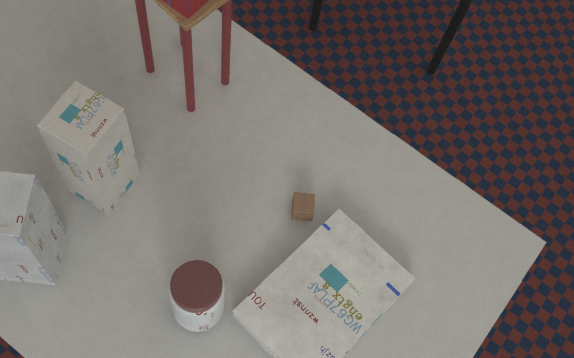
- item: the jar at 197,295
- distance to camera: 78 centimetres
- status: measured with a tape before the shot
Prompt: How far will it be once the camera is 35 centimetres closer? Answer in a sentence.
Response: That comes to 43 centimetres.

